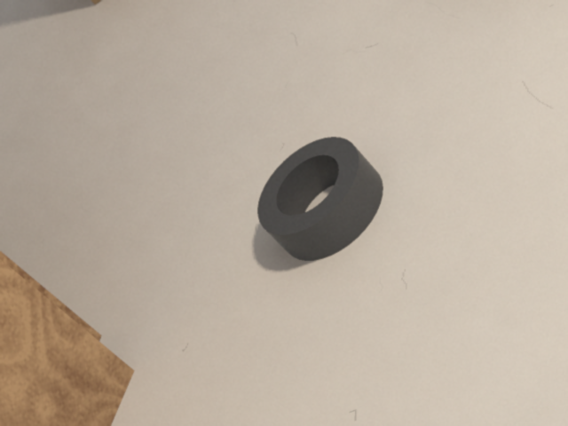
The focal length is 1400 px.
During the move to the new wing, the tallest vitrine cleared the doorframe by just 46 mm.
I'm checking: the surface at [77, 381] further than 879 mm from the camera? no
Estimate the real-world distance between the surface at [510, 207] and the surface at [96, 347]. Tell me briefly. Roughly 189 mm.
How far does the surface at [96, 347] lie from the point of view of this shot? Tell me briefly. The surface at [96, 347] sits about 602 mm away.
